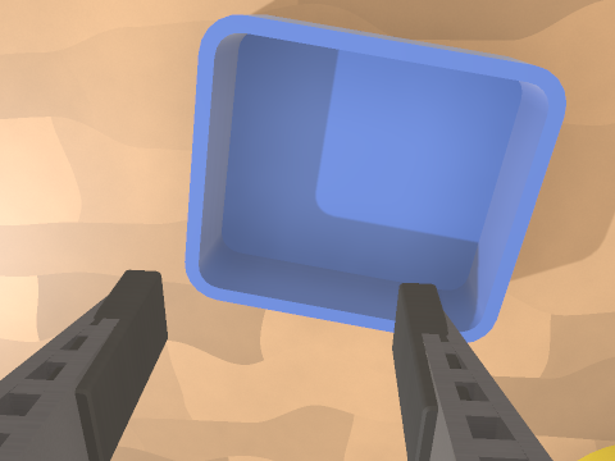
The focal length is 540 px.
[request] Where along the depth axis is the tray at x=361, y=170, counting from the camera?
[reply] roughly 10 inches
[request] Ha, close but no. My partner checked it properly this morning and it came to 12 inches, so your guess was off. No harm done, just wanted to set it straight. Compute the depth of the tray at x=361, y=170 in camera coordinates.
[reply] 12 inches
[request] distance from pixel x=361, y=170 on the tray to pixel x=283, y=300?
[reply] roughly 3.4 inches
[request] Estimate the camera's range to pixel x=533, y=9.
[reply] roughly 10.5 inches
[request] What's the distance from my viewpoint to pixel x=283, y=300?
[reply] roughly 11.4 inches
